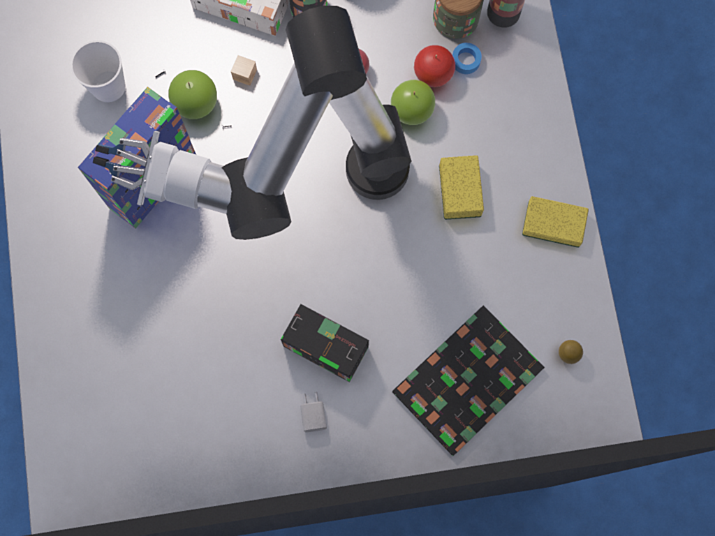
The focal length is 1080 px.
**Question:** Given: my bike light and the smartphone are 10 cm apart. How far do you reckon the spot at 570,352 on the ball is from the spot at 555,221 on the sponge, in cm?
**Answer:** 22 cm

